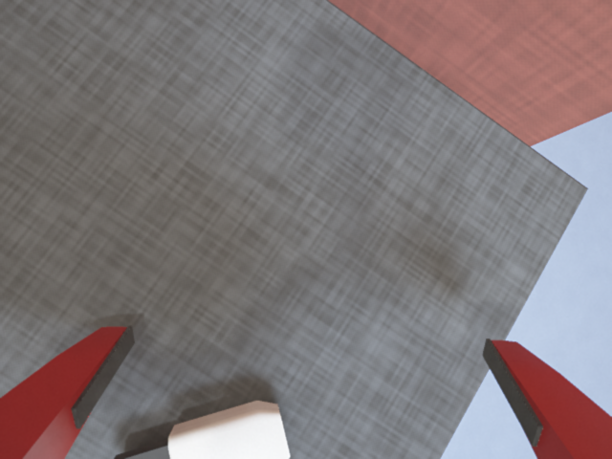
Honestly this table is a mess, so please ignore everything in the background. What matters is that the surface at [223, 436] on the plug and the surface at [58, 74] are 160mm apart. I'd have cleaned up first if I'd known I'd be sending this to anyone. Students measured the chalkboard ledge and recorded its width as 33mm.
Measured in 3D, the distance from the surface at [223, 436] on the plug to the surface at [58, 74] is 160mm.
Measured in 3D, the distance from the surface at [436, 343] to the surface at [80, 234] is 158mm.
